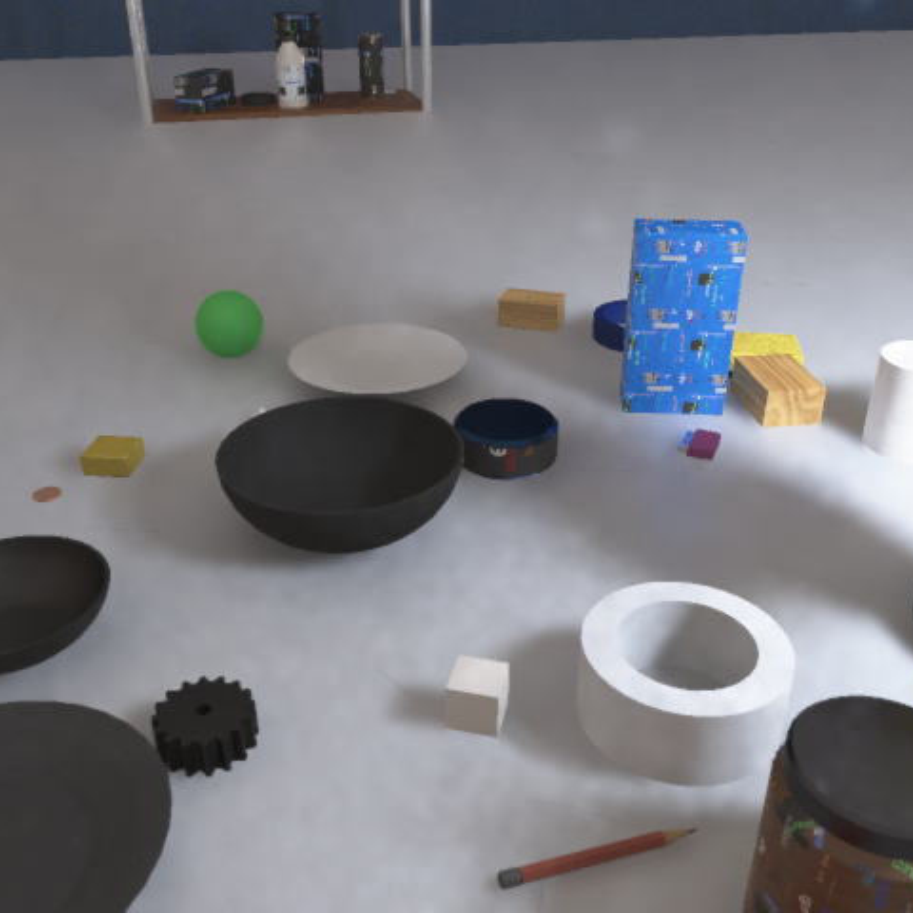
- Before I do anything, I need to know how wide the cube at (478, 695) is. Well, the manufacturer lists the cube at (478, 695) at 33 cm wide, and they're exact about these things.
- It looks closer to 33mm, so I'd double-check that 33 cm.
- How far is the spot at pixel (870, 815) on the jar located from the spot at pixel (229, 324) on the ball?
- 751mm.
